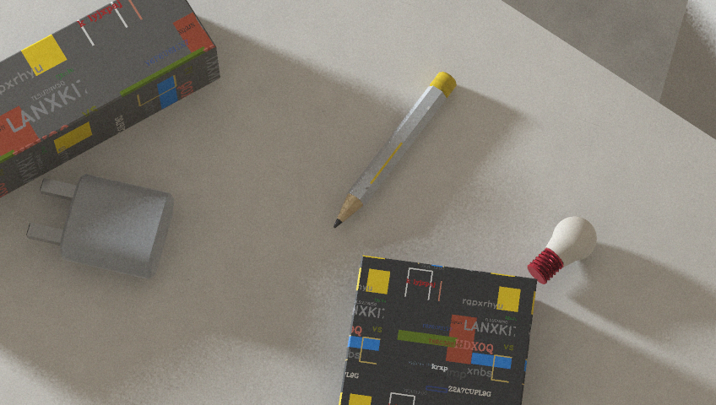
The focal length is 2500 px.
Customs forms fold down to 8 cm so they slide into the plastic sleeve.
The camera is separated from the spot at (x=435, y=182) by 114 cm.
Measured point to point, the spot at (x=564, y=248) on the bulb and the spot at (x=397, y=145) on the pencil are 9 cm apart.
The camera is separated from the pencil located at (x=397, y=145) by 114 cm.
